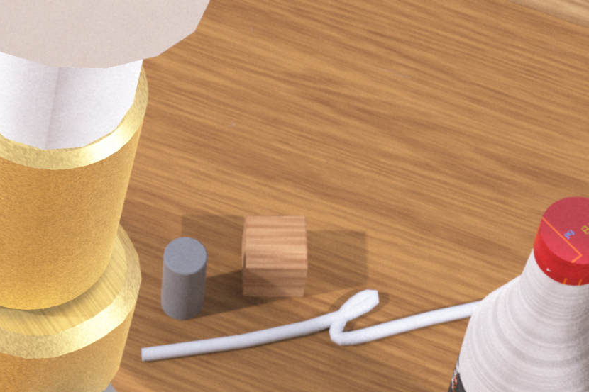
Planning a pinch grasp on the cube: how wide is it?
~3.1 cm.

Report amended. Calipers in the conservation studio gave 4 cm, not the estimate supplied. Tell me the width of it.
4 cm.

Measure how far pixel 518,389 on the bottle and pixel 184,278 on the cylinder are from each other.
~25.8 cm.

